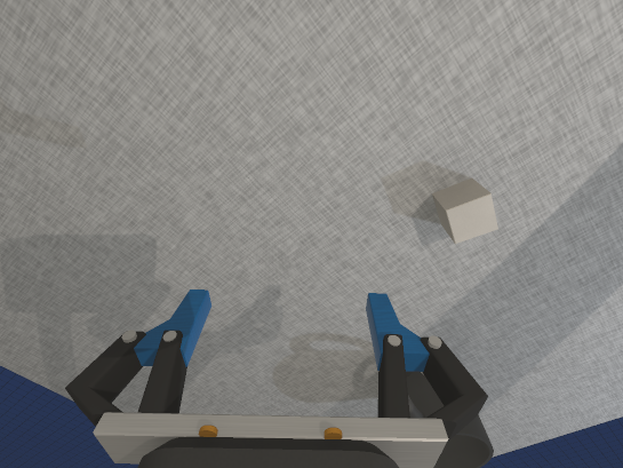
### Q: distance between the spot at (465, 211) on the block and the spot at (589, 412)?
14.2 inches.

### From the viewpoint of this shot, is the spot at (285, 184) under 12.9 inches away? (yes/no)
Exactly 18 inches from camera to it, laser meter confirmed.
No.

